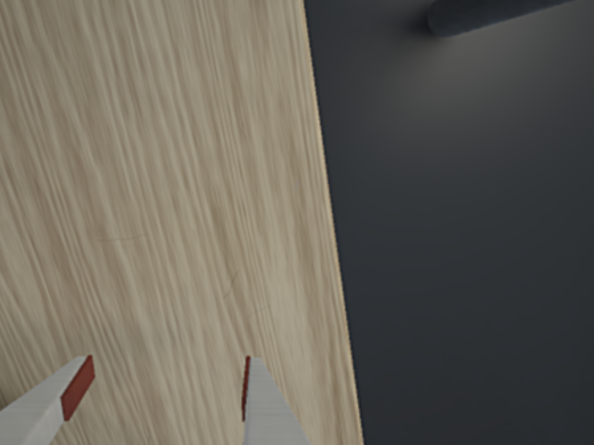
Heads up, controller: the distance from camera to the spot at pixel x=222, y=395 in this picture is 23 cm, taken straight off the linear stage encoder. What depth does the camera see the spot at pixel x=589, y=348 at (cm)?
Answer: 125.9
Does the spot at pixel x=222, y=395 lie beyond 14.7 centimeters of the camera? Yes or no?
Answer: yes
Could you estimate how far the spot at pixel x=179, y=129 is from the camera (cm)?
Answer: 19.1
